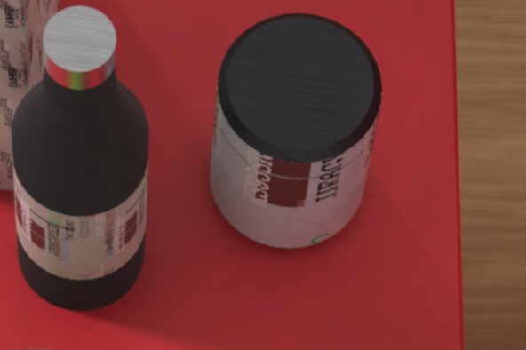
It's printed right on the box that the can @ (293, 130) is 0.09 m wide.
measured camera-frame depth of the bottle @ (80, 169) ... 1.72 m
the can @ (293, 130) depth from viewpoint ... 1.79 m
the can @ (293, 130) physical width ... 0.09 m
